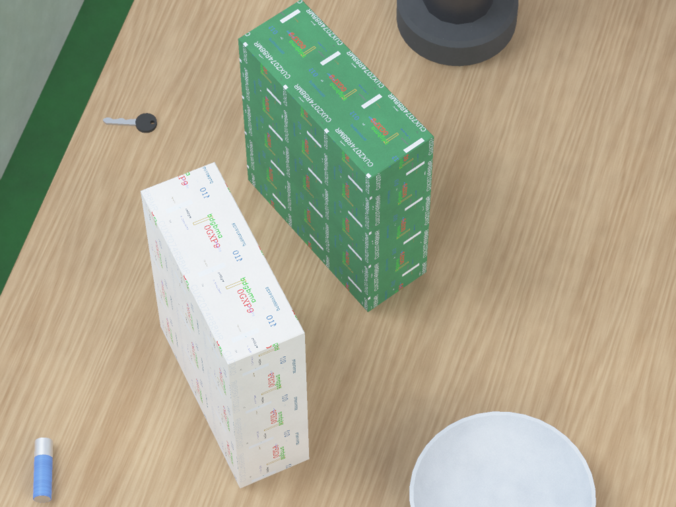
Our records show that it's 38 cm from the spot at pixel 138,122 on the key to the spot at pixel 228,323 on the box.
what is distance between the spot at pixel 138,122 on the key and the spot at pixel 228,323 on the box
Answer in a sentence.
Measured in 3D, the distance from the spot at pixel 138,122 on the key to the spot at pixel 228,323 on the box is 38 cm.
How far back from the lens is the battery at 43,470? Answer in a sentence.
In camera coordinates, the battery at 43,470 has a depth of 176 cm.
